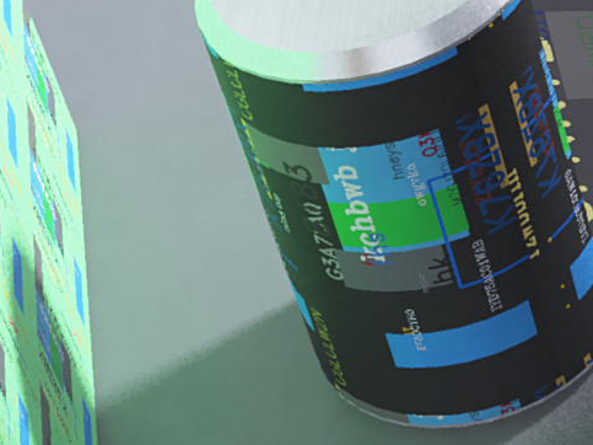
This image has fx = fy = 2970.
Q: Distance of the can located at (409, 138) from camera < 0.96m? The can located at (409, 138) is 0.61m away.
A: Yes.
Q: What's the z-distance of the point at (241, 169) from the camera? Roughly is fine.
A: 0.76m.
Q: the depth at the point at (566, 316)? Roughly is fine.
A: 0.66m.
